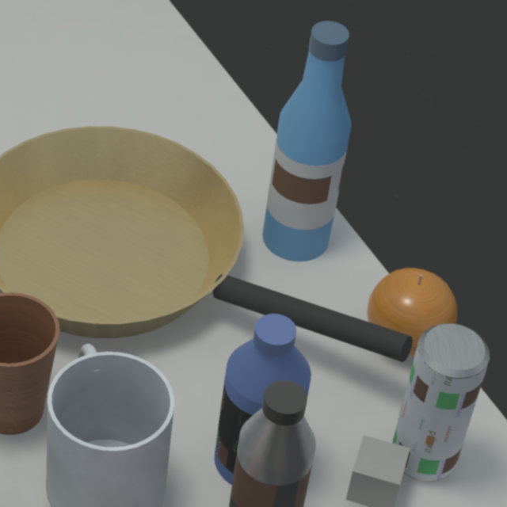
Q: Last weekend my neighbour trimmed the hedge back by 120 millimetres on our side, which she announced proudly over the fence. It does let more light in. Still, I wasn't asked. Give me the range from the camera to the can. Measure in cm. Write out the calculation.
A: Actual size: about 5.1 cm
Opposite edges: (405, 393), (472, 411)
Size in the image = sqrt((472 - 405)^2 + (411 - 393)^2) = 69 px
Focal length: about 1650 px
Distance from the camera = focal length * actual size / size in the image = 1650 * 5.1 / 69 = 122.0 cm
